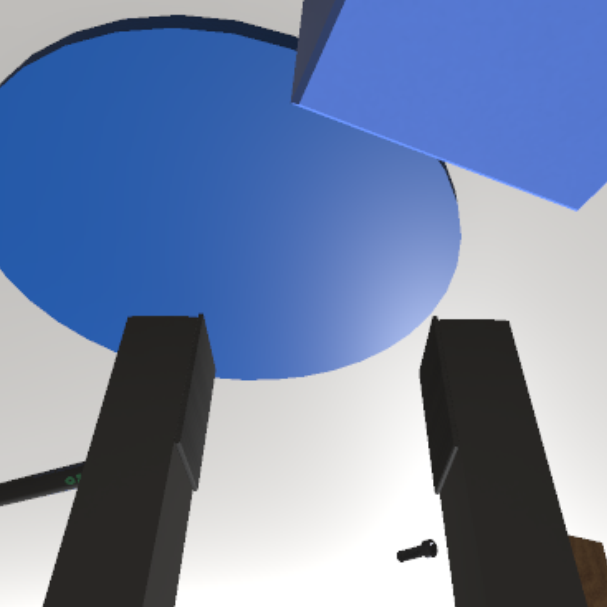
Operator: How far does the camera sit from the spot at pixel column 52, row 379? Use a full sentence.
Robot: The range from the camera to the spot at pixel column 52, row 379 is 170 mm.
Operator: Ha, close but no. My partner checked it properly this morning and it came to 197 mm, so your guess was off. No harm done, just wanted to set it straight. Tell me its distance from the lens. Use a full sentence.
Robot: Measured from the camera, the spot at pixel column 52, row 379 is 197 mm away.
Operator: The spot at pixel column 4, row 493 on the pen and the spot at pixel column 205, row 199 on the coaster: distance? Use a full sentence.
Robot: The straight-line distance between the spot at pixel column 4, row 493 on the pen and the spot at pixel column 205, row 199 on the coaster is 215 mm.
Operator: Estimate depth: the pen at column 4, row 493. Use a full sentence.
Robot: The camera sees the pen at column 4, row 493 at a depth of 267 mm.
